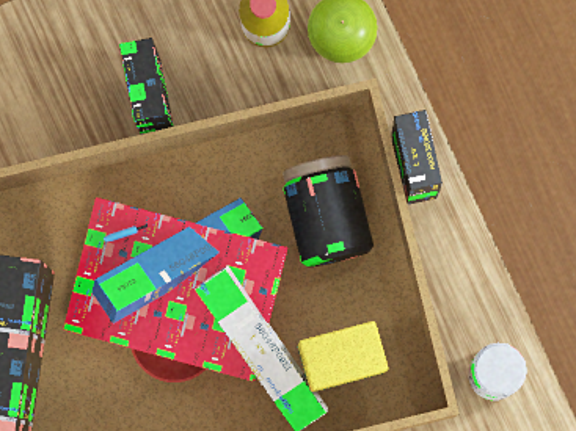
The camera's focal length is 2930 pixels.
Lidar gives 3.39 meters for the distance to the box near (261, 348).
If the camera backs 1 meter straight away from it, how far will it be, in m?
That comes to 4.39 meters.
